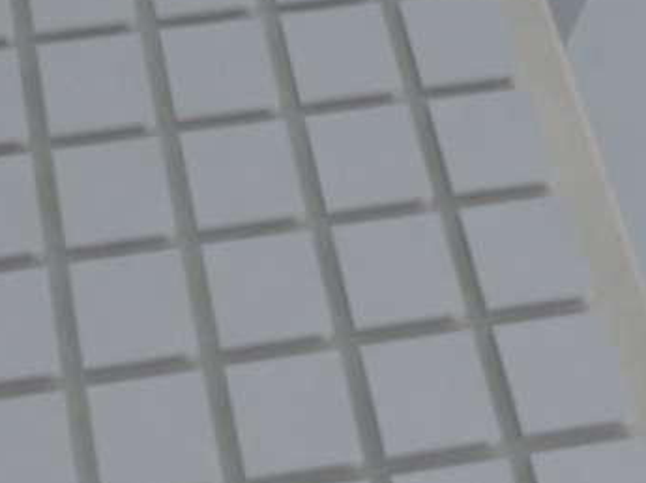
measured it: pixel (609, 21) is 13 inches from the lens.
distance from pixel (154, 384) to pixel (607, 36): 5 inches
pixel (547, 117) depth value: 12 inches
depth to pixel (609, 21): 13 inches
